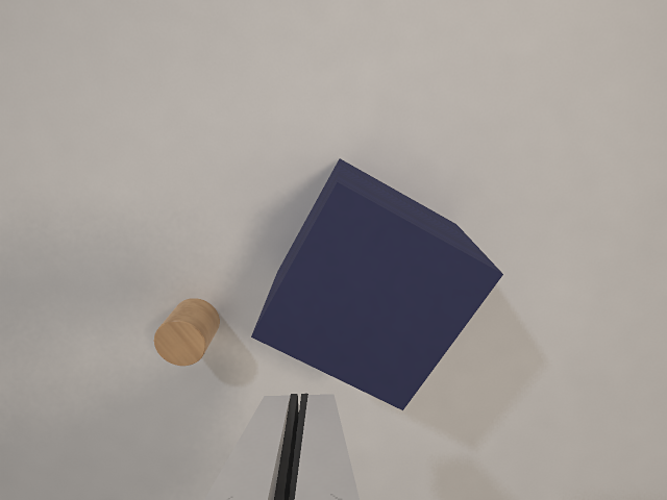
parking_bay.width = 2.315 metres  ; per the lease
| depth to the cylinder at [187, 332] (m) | 0.161 |
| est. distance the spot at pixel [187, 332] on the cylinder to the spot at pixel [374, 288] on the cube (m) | 0.081 |
